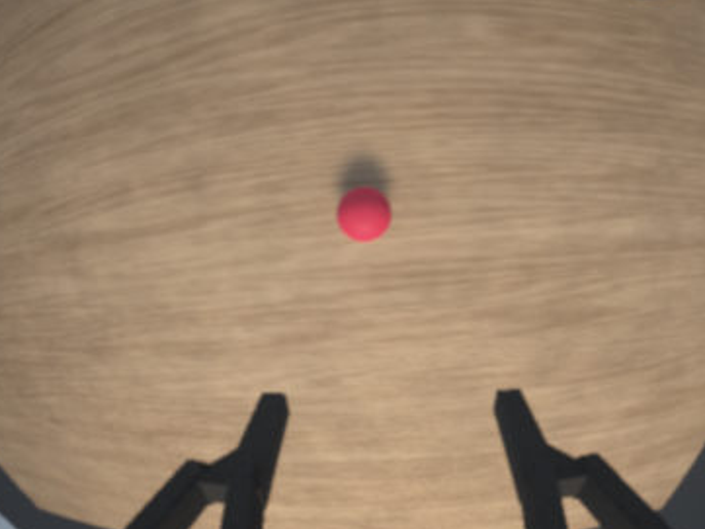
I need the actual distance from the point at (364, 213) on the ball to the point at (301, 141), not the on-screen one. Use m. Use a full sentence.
The straight-line distance between the point at (364, 213) on the ball and the point at (301, 141) is 0.075 m.

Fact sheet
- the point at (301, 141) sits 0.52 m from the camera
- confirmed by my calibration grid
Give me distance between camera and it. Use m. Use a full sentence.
The distance from the camera to the point at (301, 141) is 0.52 m.

